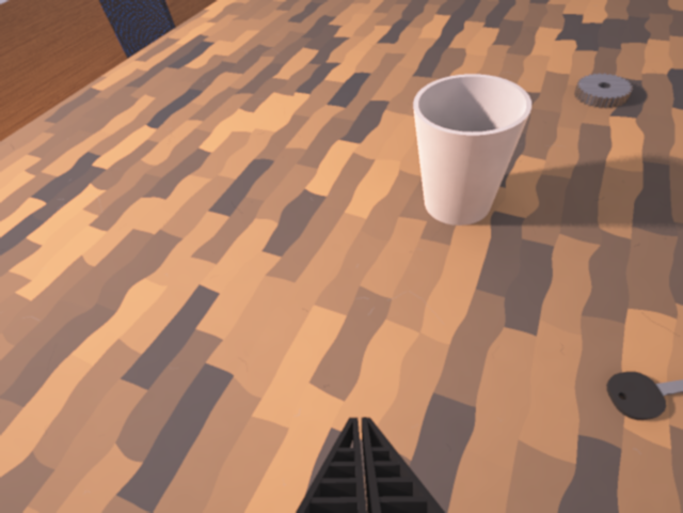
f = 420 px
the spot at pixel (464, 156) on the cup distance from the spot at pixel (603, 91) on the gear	0.232 m
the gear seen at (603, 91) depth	0.388 m
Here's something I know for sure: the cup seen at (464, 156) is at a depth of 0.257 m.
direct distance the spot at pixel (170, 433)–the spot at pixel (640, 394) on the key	0.255 m
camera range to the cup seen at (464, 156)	0.257 m
